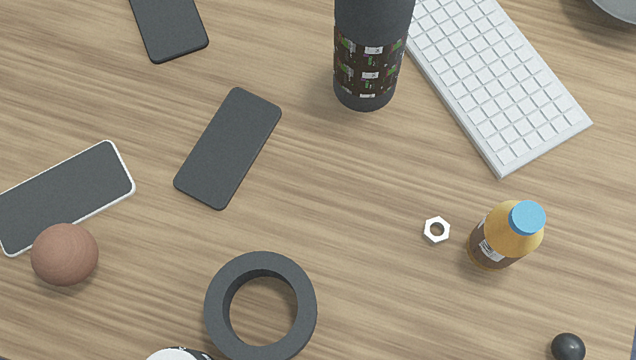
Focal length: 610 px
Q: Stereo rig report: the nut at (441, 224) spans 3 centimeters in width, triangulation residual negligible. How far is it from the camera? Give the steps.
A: Actual size = 3.0 cm, as given
Endpoints: (423, 228), (448, 232)
Size in the image = √((448 − 423)² + (232 − 228)²) = 25 px
Depth = focal length × actual size ÷ size in the image = 610 × 3.0 ÷ 25 = 73.2 cm
